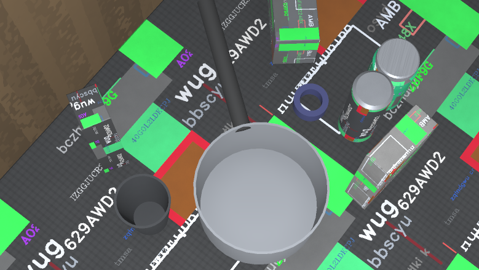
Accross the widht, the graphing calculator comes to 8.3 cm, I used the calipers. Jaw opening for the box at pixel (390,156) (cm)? 4.2 cm
